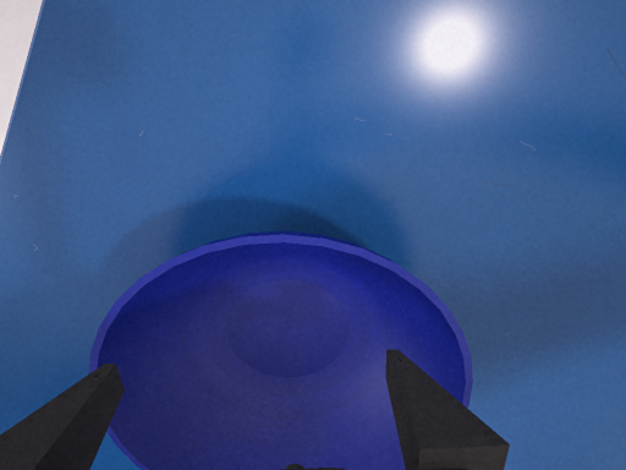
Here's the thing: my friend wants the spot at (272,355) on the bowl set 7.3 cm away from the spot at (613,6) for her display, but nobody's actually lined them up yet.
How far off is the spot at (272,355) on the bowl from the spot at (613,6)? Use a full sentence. The direct distance between the spot at (272,355) on the bowl and the spot at (613,6) works out to 21.6 cm.
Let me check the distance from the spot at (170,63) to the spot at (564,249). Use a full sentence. The segment joining the spot at (170,63) and the spot at (564,249) has a length of 20 cm.
